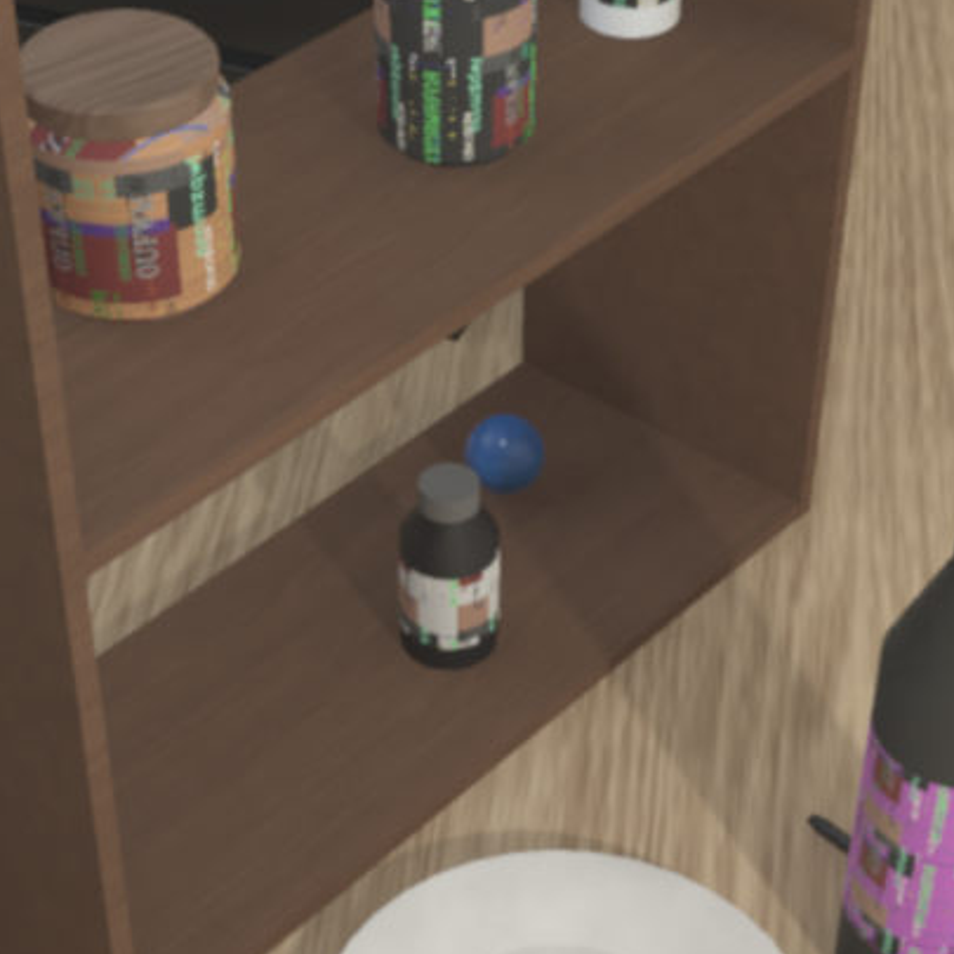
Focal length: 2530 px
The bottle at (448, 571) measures 1.9 in across.
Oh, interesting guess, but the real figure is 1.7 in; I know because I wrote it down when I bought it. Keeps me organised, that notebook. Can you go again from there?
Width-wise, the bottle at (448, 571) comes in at 1.7 in.
